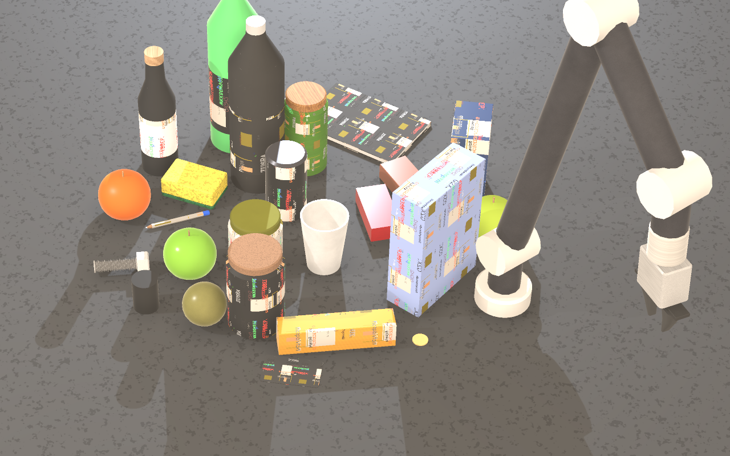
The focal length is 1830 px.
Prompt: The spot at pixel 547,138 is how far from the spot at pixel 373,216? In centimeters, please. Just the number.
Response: 47

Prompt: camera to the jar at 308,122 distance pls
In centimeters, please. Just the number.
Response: 291

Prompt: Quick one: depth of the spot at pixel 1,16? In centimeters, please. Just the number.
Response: 330

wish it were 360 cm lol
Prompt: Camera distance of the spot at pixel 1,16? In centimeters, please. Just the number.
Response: 330

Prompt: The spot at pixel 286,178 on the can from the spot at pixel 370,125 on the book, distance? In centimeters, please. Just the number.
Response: 29

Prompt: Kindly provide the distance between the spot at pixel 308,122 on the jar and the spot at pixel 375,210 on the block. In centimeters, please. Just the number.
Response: 18

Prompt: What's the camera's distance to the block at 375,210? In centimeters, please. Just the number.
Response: 290

